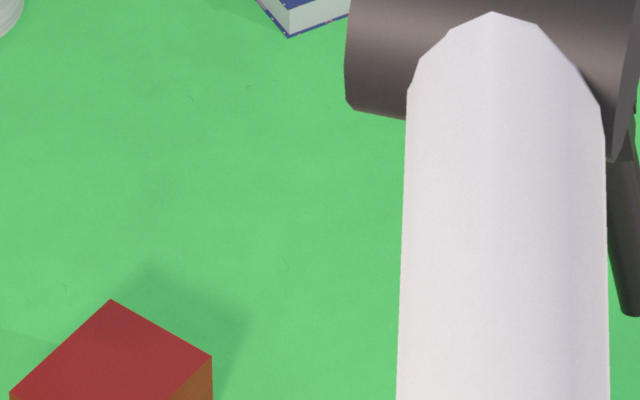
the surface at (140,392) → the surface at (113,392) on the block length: 11 millimeters
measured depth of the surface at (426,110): 614 millimeters
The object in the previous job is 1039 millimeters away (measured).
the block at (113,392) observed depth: 1080 millimeters
